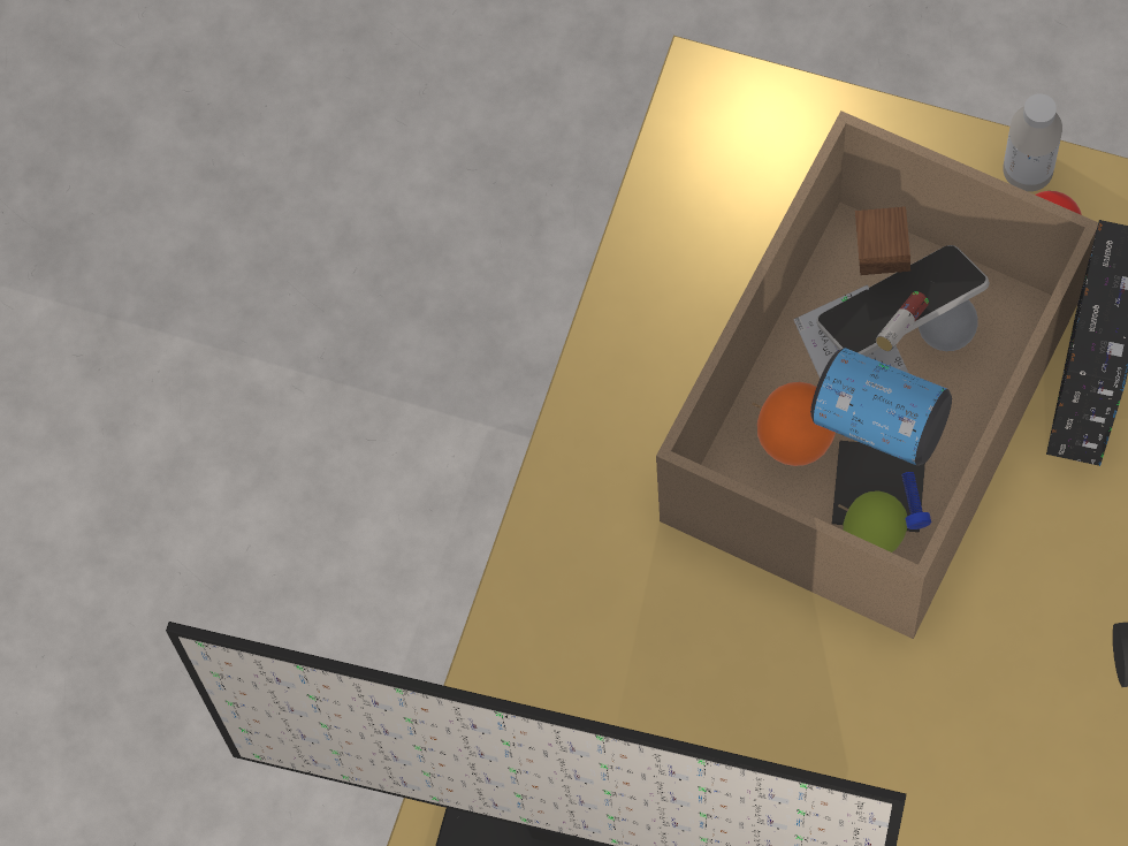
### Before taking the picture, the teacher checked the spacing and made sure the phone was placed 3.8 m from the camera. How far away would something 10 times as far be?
38 m

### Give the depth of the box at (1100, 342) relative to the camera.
3.62 m

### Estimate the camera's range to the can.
3.65 m

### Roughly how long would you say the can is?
0.15 m

